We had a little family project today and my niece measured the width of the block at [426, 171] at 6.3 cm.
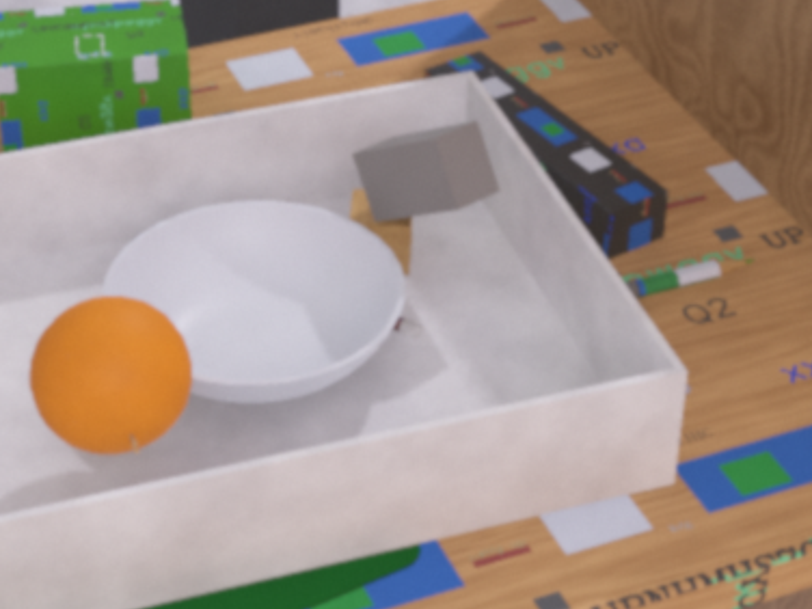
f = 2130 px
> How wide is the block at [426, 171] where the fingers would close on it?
6.3 cm
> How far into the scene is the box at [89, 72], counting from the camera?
Depth: 178.3 cm.
